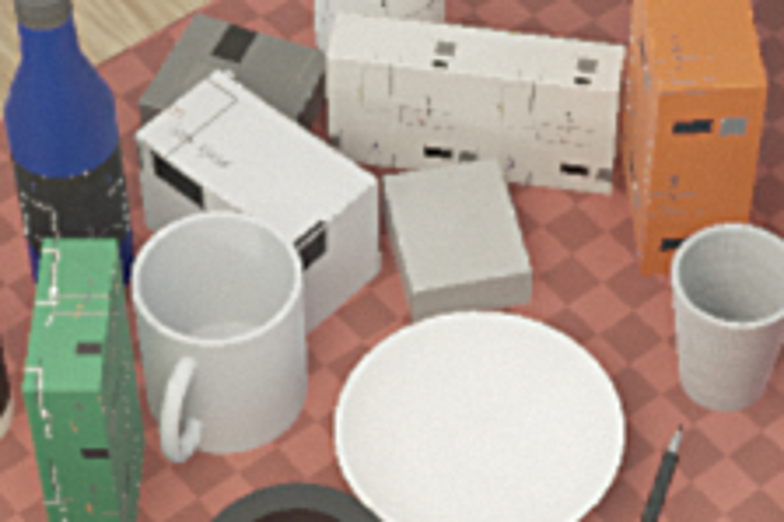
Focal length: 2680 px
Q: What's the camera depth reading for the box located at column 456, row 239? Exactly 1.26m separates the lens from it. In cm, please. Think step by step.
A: Depth = 126.0 cm (from the question)
There's nothing to calculate: the depth is 126.0 cm.
